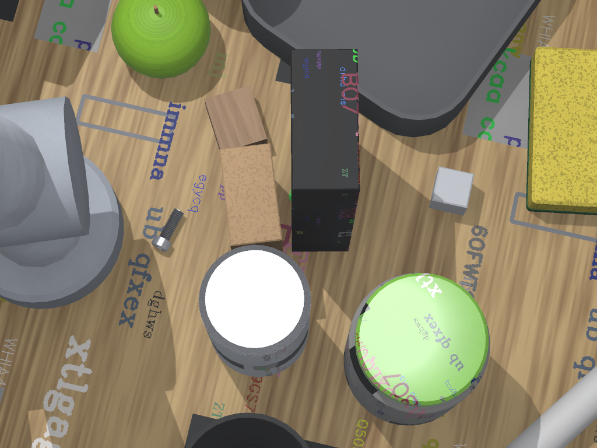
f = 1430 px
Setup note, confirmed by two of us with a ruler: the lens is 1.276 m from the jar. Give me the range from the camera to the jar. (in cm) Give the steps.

Depth: about 127.6 cm, as given
There's nothing to calculate: the depth is 127.6 cm.
